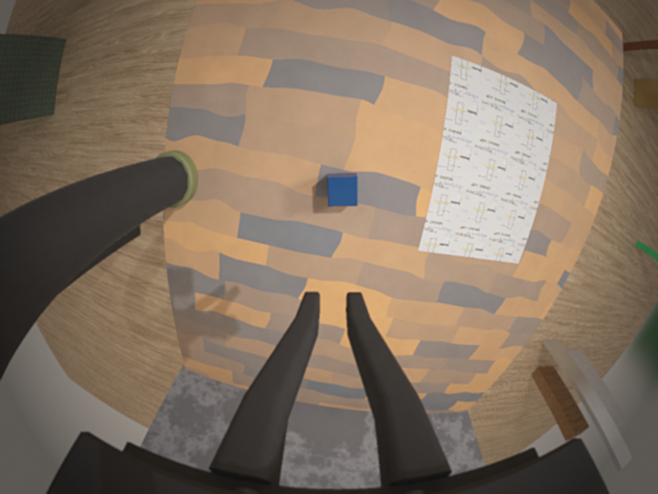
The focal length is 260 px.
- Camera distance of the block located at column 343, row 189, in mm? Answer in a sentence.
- Relative to the camera, the block located at column 343, row 189 sits at a depth of 309 mm.
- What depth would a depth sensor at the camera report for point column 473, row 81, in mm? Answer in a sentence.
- The range from the camera to point column 473, row 81 is 266 mm.
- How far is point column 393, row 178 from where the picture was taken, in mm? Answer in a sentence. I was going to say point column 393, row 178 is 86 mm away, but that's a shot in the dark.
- Along the camera's viewing axis, point column 393, row 178 is 336 mm out.
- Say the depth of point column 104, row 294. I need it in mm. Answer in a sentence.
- Point column 104, row 294 is at a depth of 1471 mm.
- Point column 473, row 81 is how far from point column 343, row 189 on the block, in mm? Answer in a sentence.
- In the real scene, point column 343, row 189 on the block and point column 473, row 81 are separated by 250 mm, point to point.
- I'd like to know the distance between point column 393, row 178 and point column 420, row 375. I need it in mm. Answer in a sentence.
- The straight-line distance between point column 393, row 178 and point column 420, row 375 is 437 mm.
